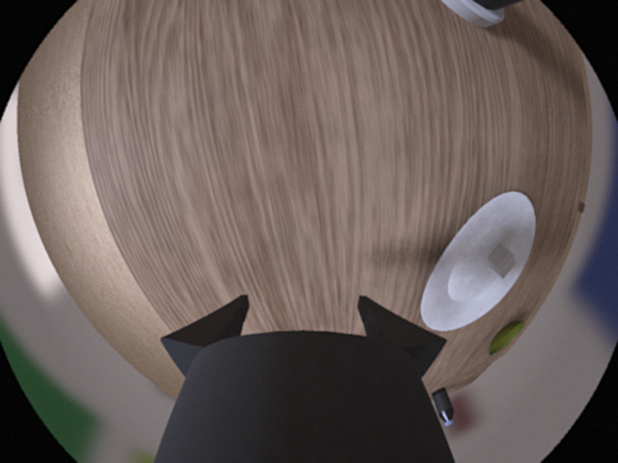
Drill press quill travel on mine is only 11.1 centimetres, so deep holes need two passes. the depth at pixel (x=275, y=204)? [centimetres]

14.3

